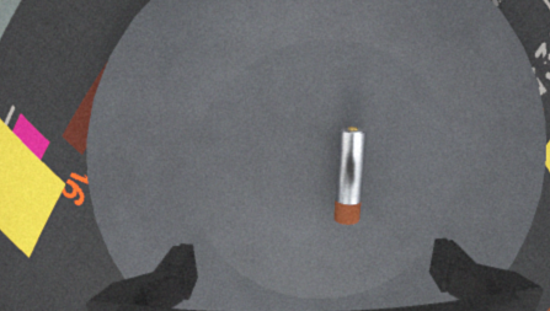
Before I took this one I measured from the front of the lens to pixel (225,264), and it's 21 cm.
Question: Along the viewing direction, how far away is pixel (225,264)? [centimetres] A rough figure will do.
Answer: 21 cm

